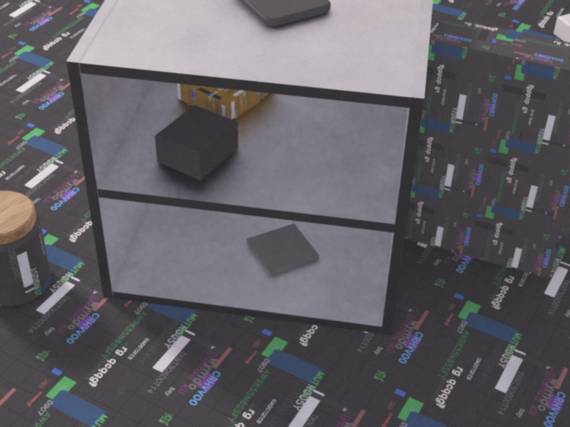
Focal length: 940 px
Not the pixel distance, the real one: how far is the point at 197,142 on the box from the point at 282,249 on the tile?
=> around 20.1 cm
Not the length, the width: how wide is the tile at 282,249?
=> around 6.4 cm
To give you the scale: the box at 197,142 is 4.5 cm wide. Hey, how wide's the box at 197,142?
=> 4.5 cm
